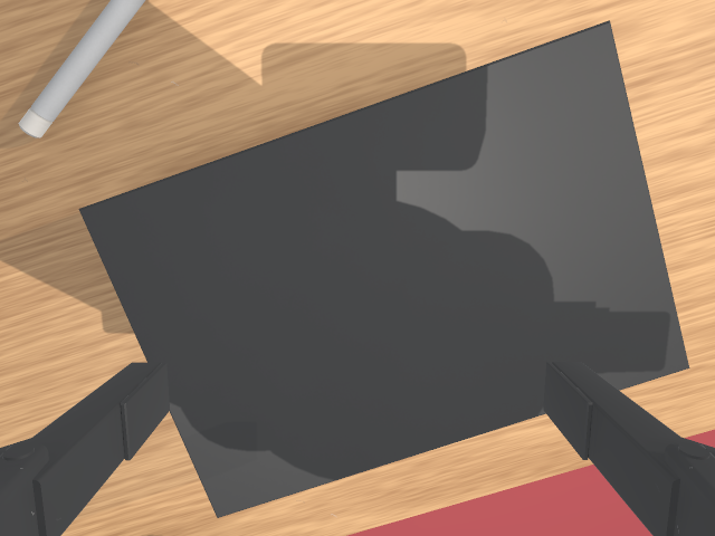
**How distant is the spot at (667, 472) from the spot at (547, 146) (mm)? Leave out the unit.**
109

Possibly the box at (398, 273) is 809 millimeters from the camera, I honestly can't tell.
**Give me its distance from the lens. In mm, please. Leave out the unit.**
175

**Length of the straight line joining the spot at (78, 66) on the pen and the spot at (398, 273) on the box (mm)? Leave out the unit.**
148

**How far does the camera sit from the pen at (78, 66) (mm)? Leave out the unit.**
201

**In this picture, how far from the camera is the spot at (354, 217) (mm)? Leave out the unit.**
171

